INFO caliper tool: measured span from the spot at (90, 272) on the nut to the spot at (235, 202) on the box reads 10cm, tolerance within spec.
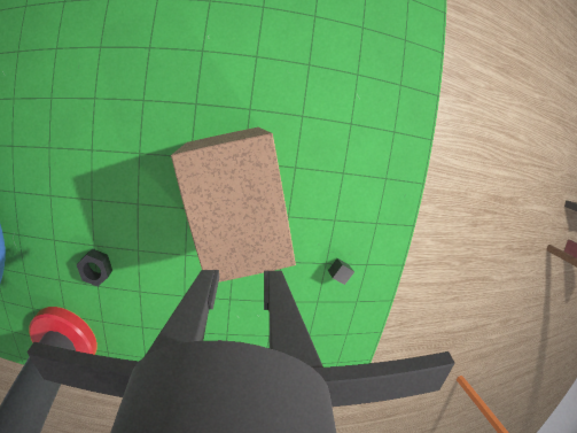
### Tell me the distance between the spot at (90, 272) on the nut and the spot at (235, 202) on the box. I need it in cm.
Straight line: 10cm.

